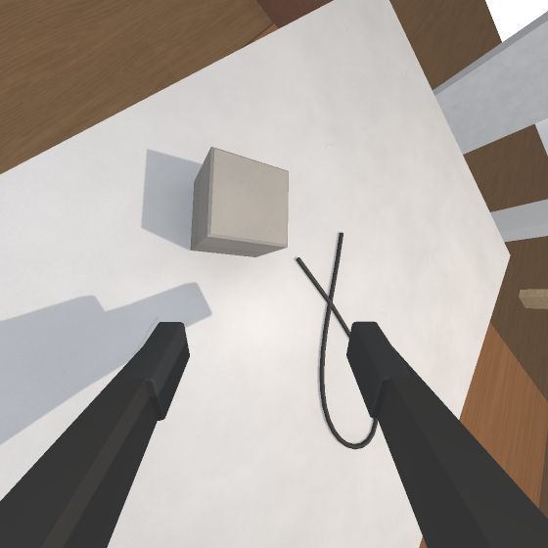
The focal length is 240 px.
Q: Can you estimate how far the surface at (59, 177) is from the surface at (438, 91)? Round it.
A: Looks like 2.36 metres.
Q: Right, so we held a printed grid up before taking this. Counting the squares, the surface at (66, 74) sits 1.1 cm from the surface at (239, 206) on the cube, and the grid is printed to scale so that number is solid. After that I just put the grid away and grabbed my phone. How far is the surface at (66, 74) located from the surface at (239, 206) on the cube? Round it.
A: I think there's been a mix-up: it looks like 1.14 metres, not 1.1 cm.
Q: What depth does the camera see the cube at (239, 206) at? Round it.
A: Around 0.11 metres.
